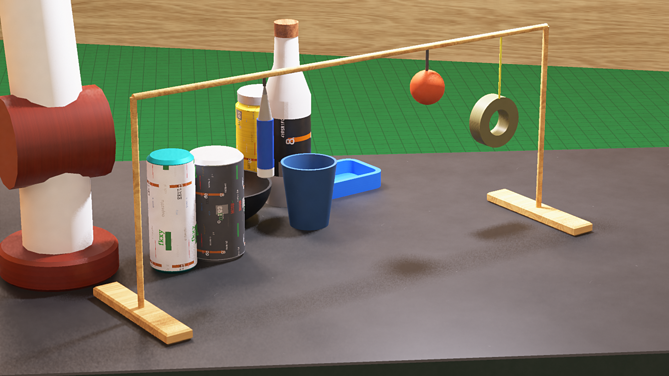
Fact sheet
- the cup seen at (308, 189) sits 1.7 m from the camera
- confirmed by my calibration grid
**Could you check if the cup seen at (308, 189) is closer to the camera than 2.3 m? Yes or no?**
yes

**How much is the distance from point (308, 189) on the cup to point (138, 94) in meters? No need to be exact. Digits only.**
0.3

